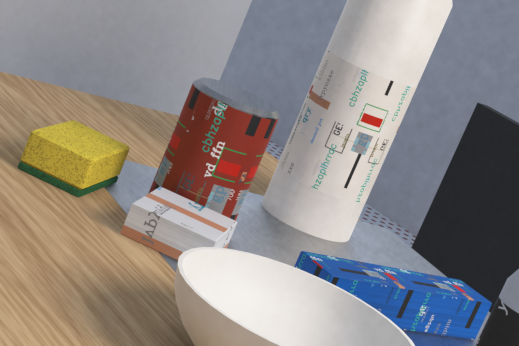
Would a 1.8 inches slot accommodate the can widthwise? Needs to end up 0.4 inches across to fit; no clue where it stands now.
nope

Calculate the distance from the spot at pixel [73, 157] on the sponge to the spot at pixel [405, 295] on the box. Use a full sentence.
The straight-line distance between the spot at pixel [73, 157] on the sponge and the spot at pixel [405, 295] on the box is 10.8 inches.

